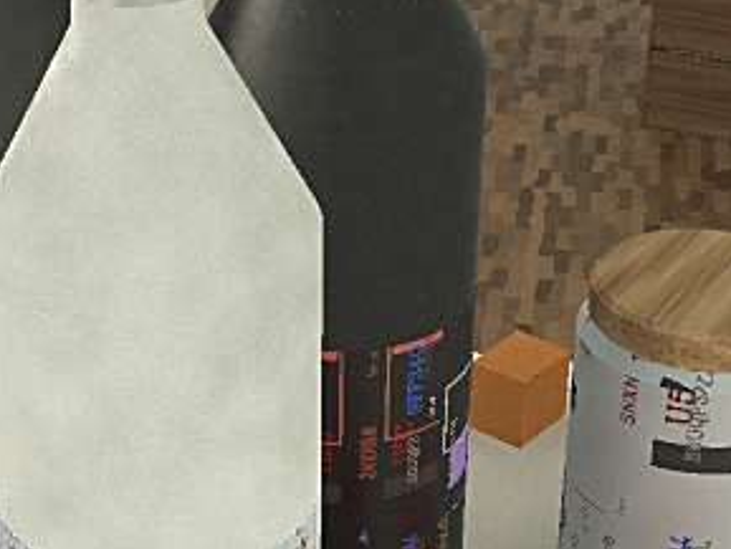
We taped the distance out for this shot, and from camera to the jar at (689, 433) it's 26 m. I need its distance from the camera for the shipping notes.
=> 26 m can't be right. It looks like about 25.8 inches.
